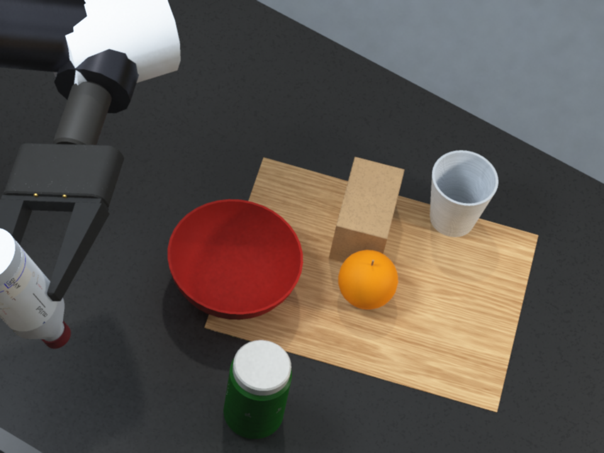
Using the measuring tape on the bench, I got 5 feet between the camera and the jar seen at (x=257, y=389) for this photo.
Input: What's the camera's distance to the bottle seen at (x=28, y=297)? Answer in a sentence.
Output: It's 4.4 feet away.
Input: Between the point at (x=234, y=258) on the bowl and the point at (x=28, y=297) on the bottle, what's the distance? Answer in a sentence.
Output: I get 1.2 feet.
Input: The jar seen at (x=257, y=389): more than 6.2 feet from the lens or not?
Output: nope
